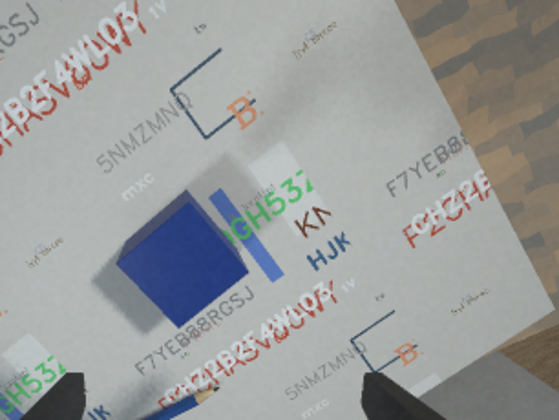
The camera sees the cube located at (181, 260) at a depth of 23.4 cm.
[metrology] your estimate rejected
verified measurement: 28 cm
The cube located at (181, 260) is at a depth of 28 cm.
